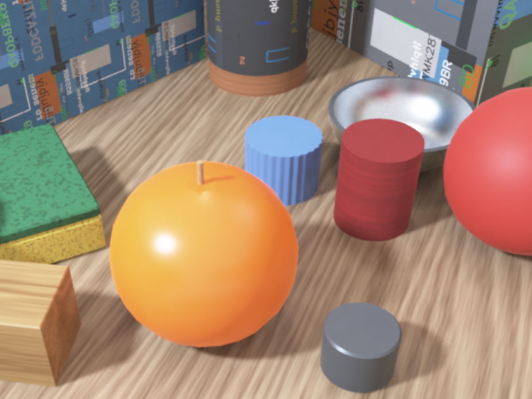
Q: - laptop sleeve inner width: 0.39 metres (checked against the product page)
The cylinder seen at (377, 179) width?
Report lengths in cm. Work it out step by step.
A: Distance ≈ 36.4 cm
Edge pixels: (338, 173), (416, 186)
Apparent size = √((416 - 338)² + (186 - 173)²) = 79 px
Focal length ≈ 730 px
Physical size = distance × apparent size / focal length = 36.4 × 79 / 730 = 3.9 cm
